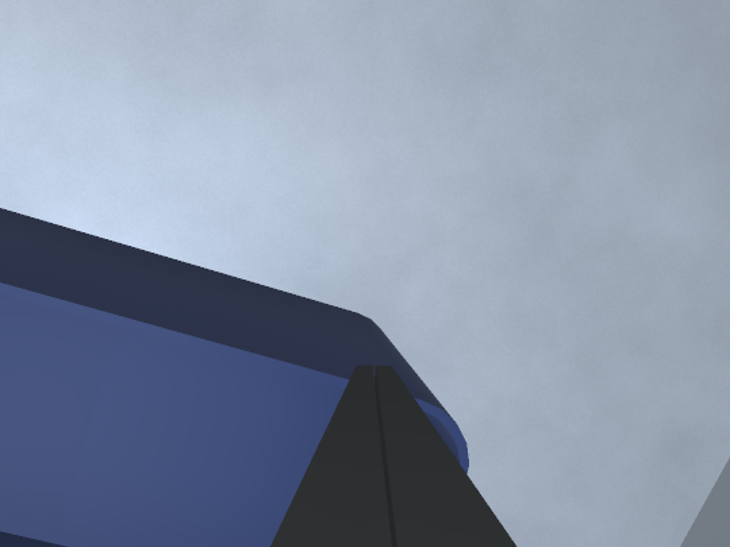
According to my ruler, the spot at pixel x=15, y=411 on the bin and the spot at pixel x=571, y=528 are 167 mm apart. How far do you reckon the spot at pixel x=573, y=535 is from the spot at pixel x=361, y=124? 140 mm.
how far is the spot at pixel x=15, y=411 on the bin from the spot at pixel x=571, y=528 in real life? 167 mm.
